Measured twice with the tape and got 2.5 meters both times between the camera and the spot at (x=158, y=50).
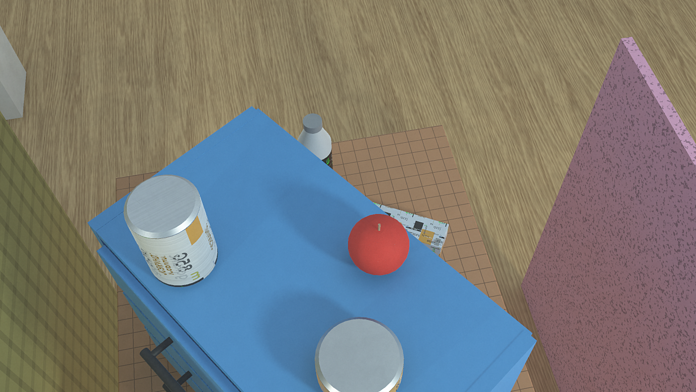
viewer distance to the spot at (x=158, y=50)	2.5 meters
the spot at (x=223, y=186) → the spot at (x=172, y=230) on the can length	0.16 meters
